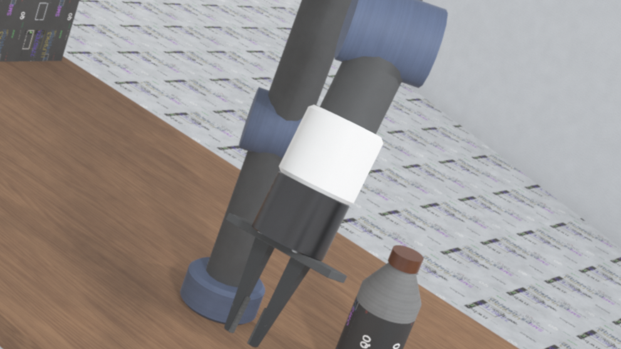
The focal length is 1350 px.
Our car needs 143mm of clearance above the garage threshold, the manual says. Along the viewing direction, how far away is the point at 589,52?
That's 4701mm.

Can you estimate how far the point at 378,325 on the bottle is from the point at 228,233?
Roughly 170mm.

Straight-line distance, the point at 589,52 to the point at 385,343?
The distance is about 3637mm.

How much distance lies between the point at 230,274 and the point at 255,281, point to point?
Around 300mm.

